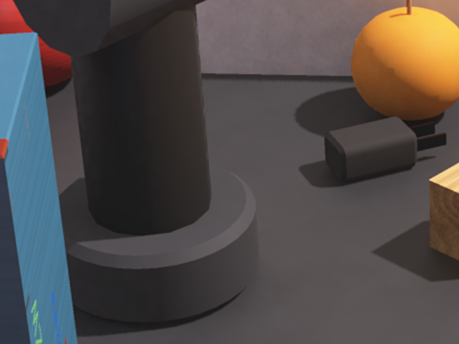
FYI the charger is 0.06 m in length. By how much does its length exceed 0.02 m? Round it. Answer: 0.04 m
